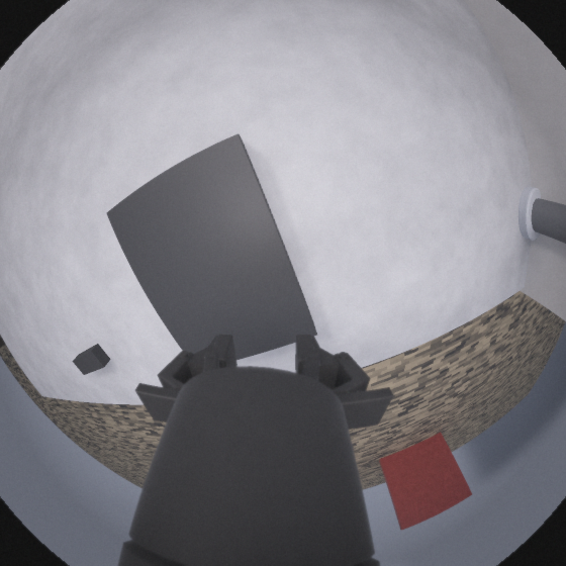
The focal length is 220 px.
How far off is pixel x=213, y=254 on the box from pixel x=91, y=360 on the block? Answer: about 10.9 inches
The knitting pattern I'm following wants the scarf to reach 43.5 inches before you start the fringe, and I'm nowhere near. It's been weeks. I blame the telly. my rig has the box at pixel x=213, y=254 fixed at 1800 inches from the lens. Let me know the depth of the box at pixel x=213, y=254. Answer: About 7 inches, going by the photo. Is 1800 inches a typo?
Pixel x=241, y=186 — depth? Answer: about 6.2 inches
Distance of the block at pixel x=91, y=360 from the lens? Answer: about 9.1 inches
